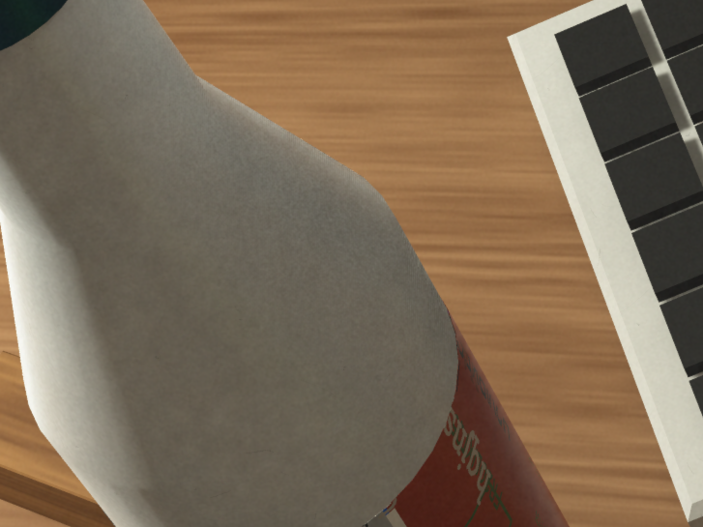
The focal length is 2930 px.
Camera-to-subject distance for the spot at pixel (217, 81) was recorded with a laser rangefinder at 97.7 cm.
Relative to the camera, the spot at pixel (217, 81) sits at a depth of 97.7 cm.
